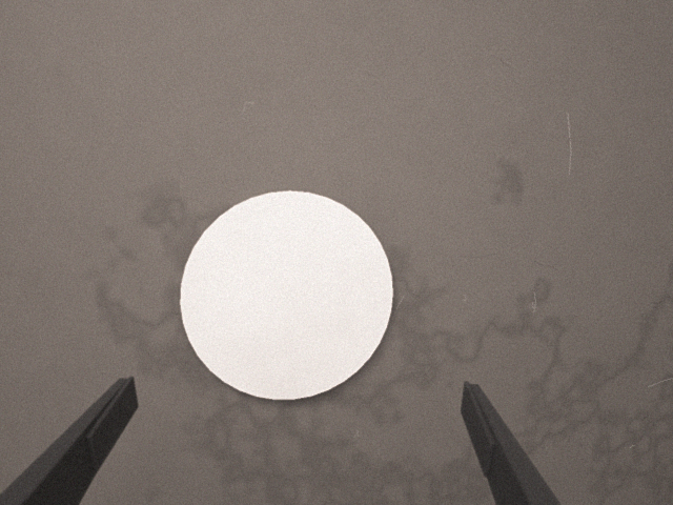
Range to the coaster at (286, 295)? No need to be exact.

18 centimeters

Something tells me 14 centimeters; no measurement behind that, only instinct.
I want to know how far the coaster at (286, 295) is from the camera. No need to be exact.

18 centimeters

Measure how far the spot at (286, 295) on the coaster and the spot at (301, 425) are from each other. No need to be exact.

6 centimeters

